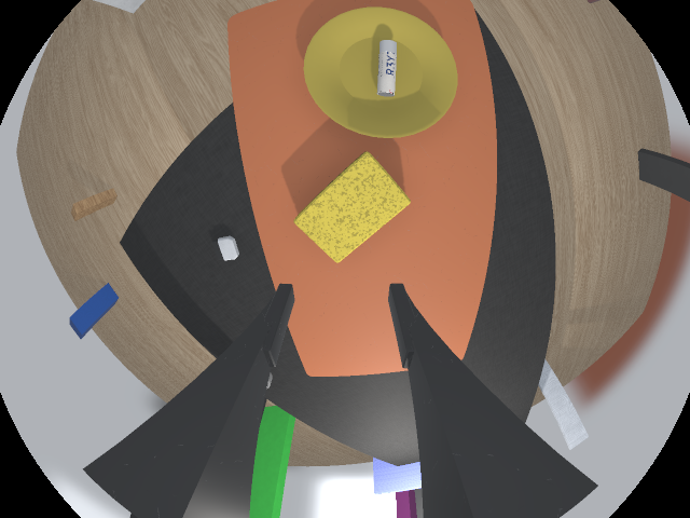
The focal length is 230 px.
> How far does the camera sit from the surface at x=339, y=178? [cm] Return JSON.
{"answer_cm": 22.4}
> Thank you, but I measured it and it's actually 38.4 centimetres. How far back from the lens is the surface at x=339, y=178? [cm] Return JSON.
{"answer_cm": 38.4}
